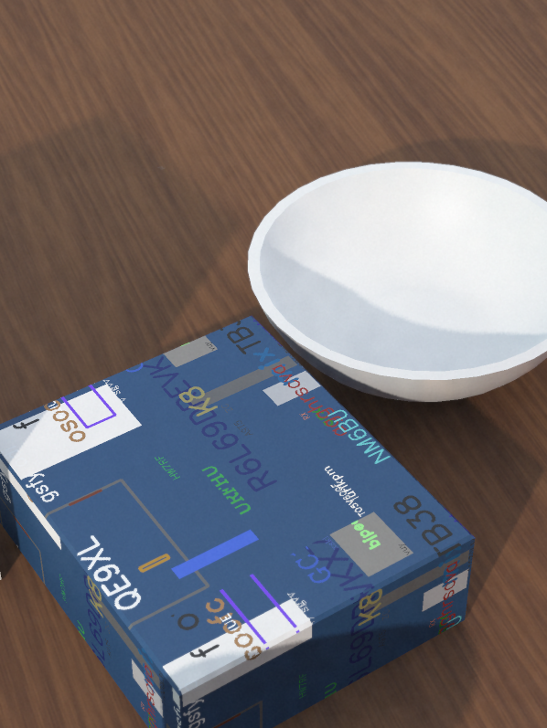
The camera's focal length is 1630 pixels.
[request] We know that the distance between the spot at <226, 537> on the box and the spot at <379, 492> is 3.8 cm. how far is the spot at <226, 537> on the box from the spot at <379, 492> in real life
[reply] 3.8 cm
